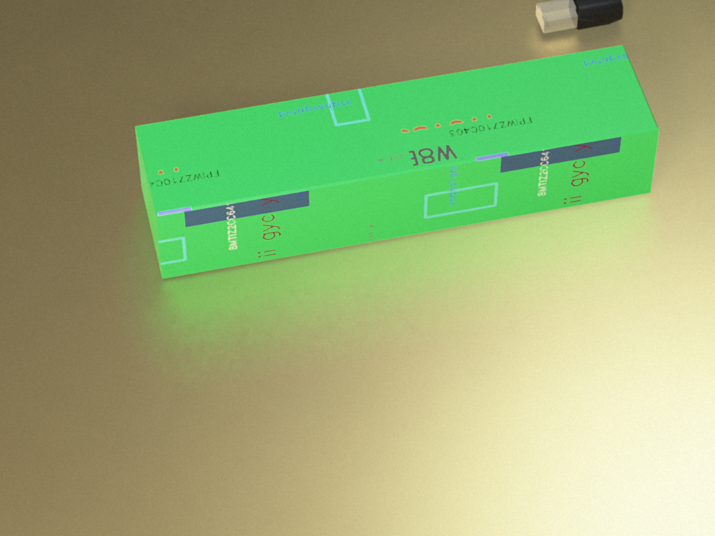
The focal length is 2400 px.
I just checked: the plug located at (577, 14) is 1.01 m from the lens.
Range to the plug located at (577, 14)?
1.01 m, going by the figure you gave.
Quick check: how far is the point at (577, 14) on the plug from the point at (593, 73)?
Straight line: 0.07 m.
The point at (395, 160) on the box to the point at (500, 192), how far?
It comes to 0.05 m.
